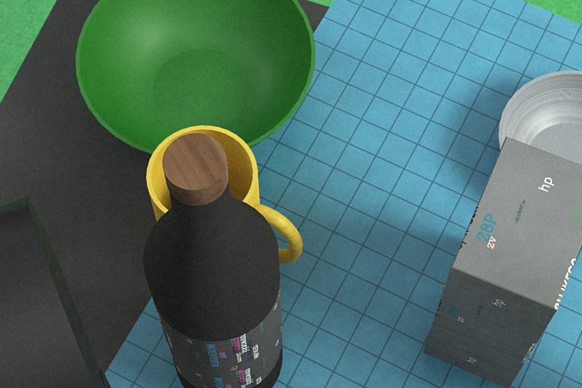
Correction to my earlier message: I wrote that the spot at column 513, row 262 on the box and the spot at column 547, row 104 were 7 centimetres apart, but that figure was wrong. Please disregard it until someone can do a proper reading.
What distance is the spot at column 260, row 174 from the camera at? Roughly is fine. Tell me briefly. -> 86 centimetres from the camera.
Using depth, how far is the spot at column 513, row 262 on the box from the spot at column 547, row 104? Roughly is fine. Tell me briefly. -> About 25 centimetres, straight-line.
